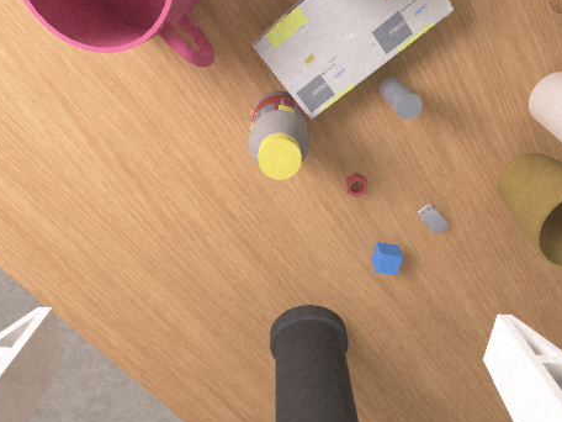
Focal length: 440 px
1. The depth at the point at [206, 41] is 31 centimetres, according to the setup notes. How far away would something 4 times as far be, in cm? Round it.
124 centimetres
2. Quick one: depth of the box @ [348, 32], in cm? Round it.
31 centimetres
